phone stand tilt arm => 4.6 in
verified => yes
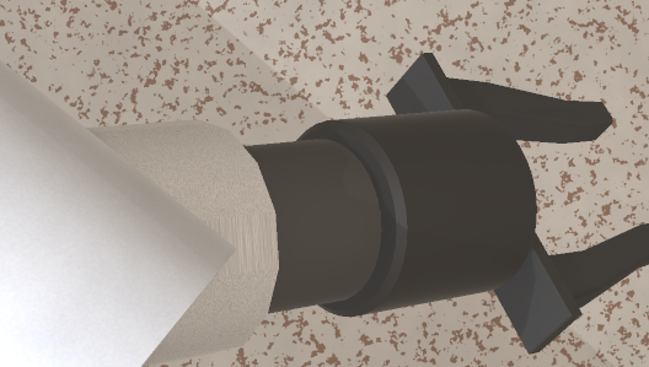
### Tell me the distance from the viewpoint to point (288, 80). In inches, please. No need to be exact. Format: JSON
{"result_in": 61}

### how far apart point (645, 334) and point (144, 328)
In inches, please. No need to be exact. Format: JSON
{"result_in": 47}

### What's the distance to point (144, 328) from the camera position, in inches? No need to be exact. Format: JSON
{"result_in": 16}

